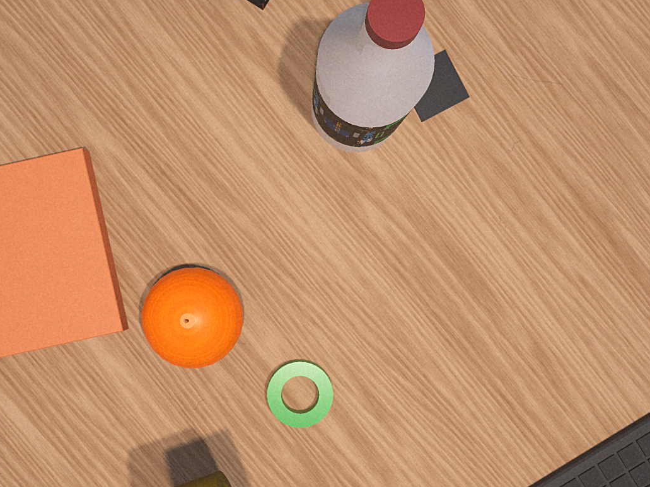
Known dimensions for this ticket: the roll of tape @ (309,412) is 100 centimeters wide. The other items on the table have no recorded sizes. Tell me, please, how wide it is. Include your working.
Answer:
100 centimeters can't be right, so I'll go by the picture.
Depth ≈ 76.0 cm
Edges: (267, 393), (332, 393)
Span in the image = 332 − 267 = 65 px
Focal length ≈ 910 px
Actual span = depth × span in the image / focal length = 76.0 × 65 / 910 = 5.4 cm
